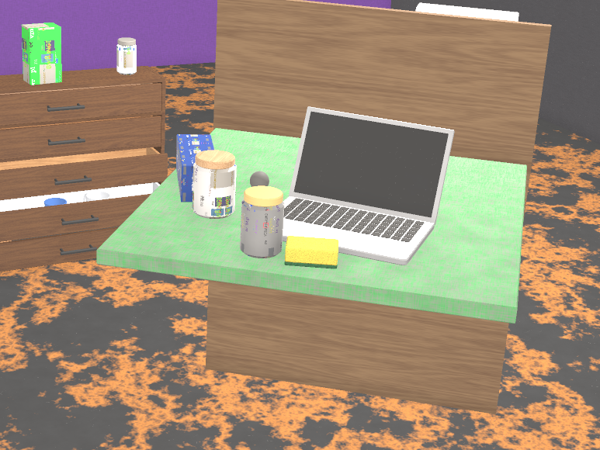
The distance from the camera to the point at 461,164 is 2.56 metres.
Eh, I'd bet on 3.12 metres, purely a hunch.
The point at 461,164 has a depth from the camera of 2.56 metres.
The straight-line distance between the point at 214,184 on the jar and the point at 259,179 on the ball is 0.18 metres.
